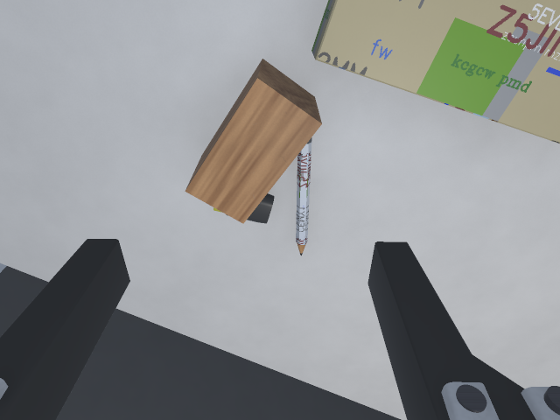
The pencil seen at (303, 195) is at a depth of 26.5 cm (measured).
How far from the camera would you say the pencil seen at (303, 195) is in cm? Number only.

26.5

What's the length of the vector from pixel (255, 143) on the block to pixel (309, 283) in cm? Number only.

17

